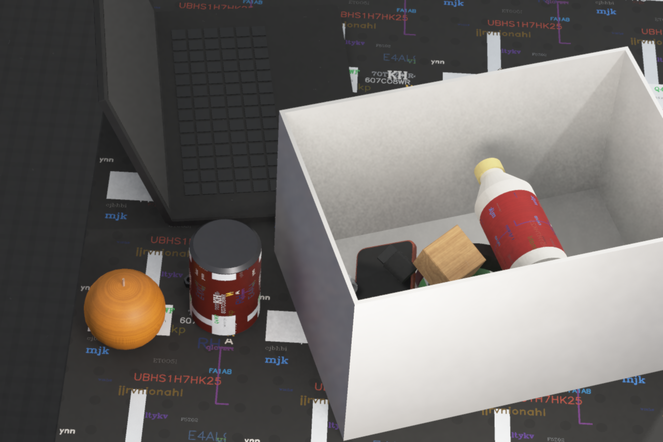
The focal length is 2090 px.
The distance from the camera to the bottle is 210 cm.
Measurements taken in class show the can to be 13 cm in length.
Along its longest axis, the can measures 13 cm.
